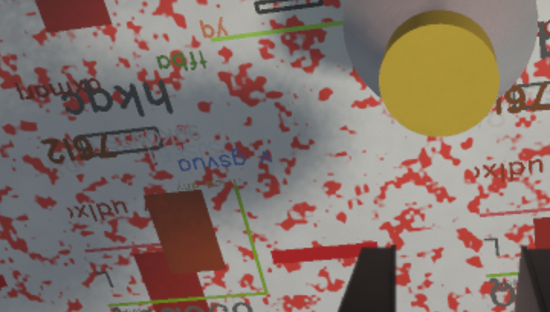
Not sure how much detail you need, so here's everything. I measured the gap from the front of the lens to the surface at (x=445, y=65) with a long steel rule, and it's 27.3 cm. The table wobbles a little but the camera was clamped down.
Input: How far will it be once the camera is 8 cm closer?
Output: 19.3 cm
